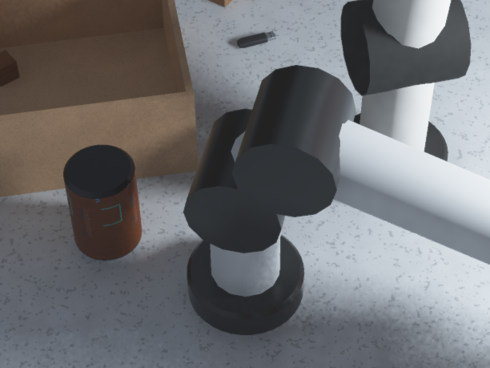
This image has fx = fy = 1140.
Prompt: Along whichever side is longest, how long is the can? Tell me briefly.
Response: The longest visible dimension of the can is 12.6 cm.

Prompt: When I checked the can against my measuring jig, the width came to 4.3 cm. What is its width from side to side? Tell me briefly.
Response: Edge to edge, the can spans 4.3 cm.

